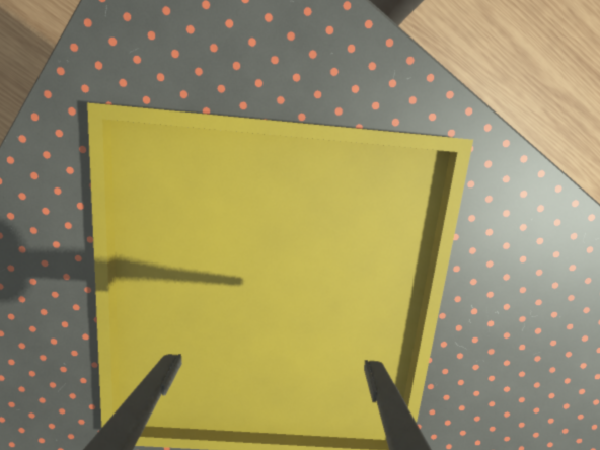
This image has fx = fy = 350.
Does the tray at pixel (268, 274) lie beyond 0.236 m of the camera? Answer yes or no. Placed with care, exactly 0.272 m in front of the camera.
Yes

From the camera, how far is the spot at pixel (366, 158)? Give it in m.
About 0.253 m

